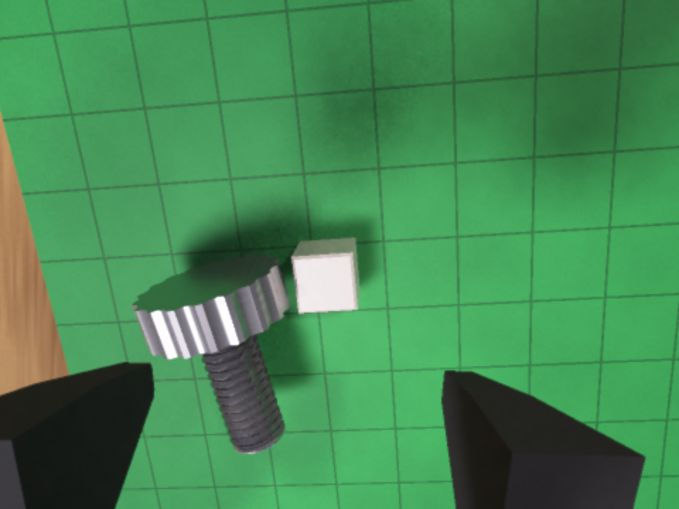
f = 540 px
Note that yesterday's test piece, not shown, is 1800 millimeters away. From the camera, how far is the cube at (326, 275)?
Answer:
177 millimeters
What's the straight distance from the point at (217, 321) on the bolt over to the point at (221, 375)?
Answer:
29 millimeters
